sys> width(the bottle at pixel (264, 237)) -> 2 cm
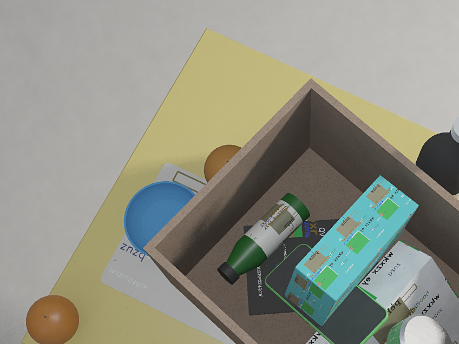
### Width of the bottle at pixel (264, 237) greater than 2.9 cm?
No.

